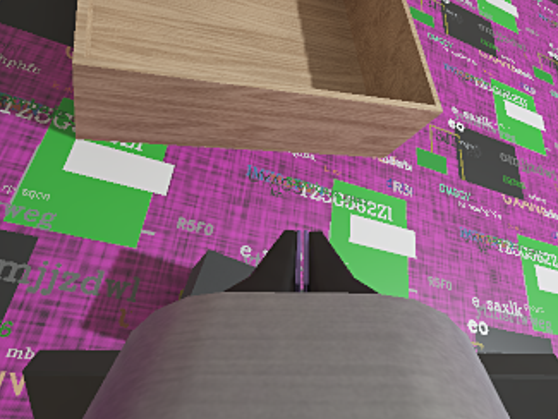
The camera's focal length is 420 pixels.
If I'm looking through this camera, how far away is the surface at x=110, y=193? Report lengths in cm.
24.1 cm

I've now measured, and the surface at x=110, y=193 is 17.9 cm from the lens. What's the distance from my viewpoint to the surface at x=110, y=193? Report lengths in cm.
17.9 cm

